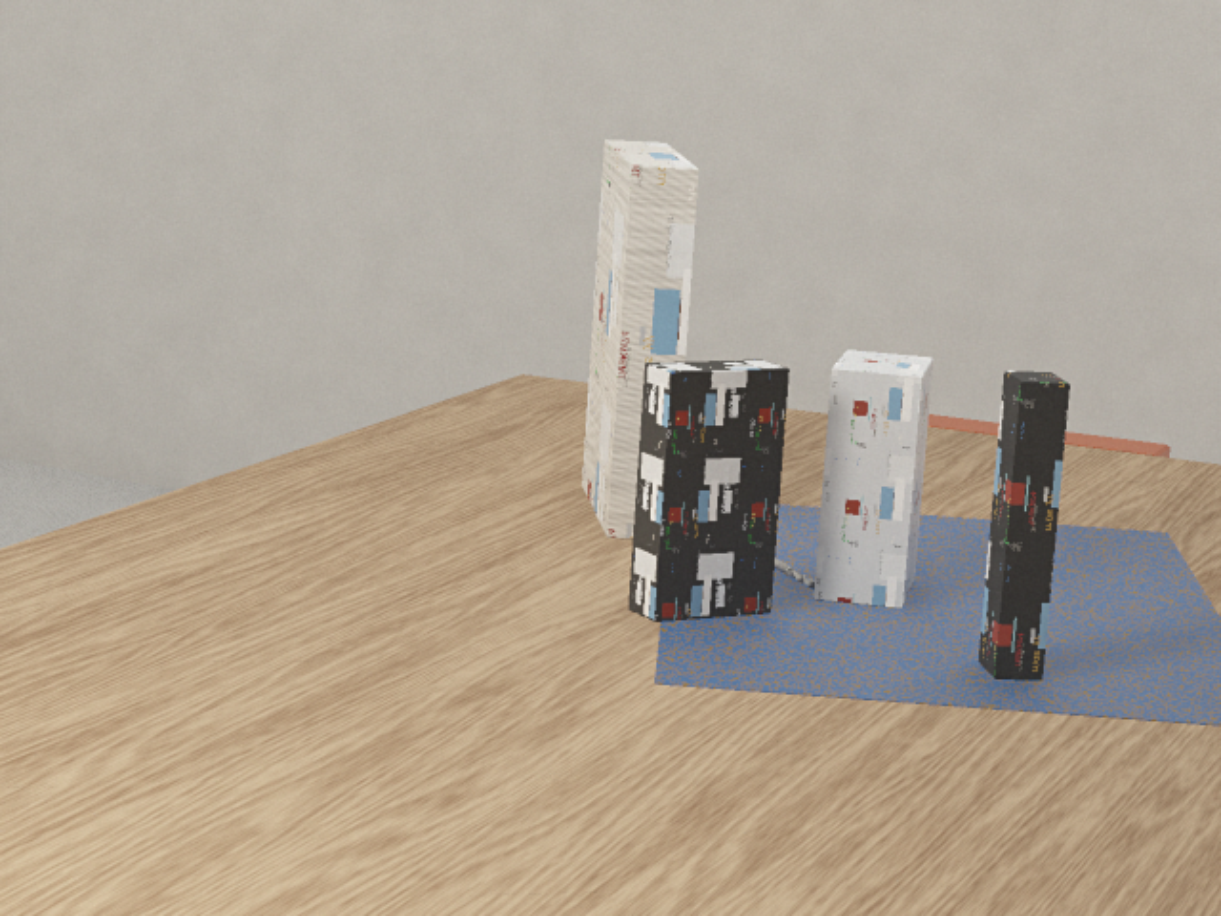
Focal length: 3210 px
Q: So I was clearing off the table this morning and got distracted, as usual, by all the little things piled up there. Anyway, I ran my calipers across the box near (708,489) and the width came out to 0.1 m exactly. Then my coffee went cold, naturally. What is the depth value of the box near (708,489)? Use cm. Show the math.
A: Real size ≈ 10.0 cm (given)
Opposite edges: (638, 485), (779, 495)
Size in the image = √((779 - 638)² + (495 - 485)²) = 141 px
Distance = focal length × real size / size in the image = 3210 × 10.0 / 141 = 227.7 cm
